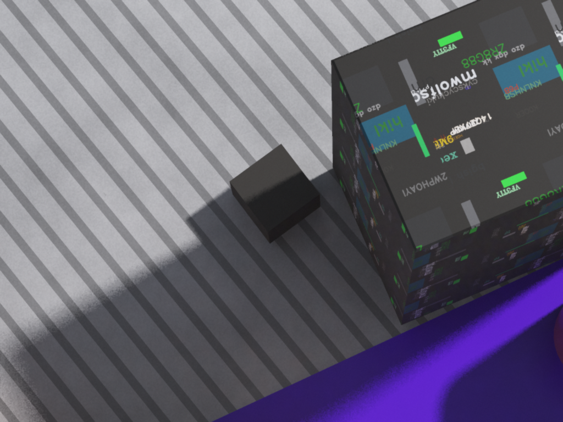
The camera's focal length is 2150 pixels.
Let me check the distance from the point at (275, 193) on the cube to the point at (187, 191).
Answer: 5 centimeters
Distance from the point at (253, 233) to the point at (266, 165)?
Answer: 4 centimeters
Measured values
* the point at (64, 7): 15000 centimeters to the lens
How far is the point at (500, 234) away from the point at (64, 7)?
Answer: 25 centimeters
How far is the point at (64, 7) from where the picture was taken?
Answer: It looks closer to 92 centimeters, so I'd double-check that 15000 centimeters.
